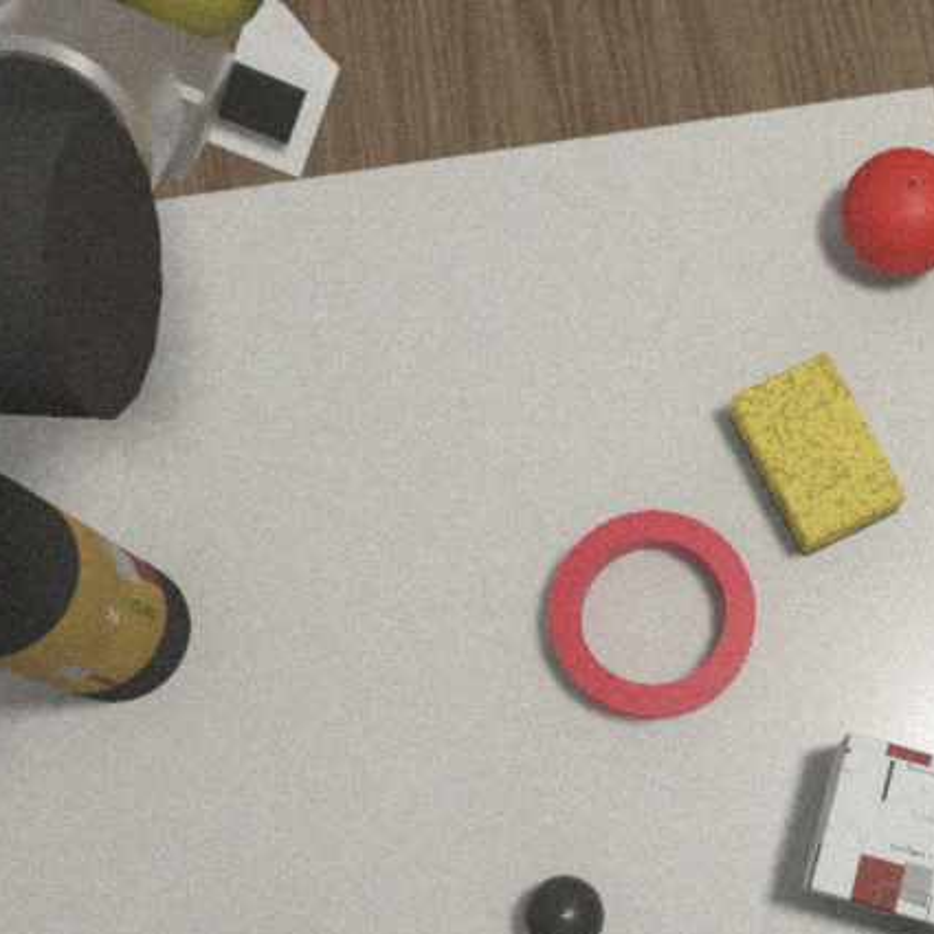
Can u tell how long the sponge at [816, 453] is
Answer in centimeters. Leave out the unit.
9.3
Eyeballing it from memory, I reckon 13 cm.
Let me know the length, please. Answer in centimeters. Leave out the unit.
9.3
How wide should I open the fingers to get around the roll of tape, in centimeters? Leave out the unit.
10.5
